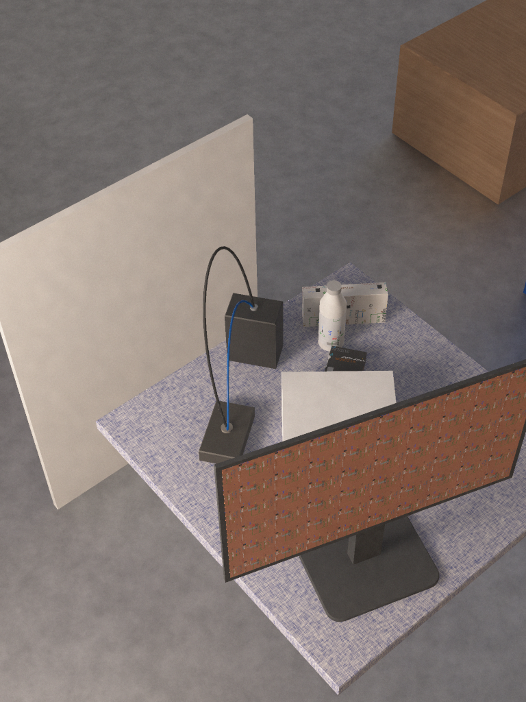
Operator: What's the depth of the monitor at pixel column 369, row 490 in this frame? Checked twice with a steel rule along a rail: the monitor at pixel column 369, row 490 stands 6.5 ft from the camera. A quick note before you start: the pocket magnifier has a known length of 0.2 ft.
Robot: 6.5 ft
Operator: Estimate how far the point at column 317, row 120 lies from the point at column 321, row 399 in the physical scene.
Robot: around 8.4 ft
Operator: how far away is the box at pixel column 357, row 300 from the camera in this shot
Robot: around 8.5 ft
